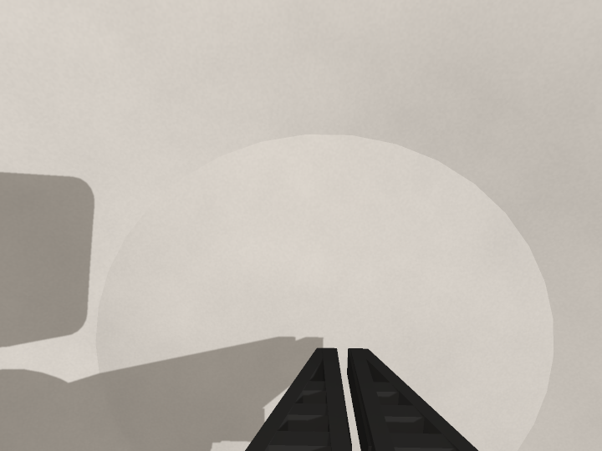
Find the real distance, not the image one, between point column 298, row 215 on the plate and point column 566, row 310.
8 cm
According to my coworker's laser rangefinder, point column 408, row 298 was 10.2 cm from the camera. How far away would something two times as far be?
20.4 cm
